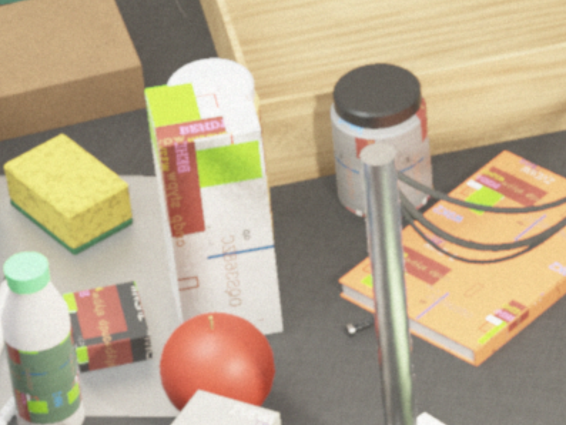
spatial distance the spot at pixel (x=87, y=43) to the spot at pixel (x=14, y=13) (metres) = 0.08
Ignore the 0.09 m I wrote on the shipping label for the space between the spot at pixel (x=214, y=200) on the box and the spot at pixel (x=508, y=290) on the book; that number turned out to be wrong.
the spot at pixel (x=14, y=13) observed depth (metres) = 2.98
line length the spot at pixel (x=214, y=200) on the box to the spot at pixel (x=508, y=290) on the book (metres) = 0.23
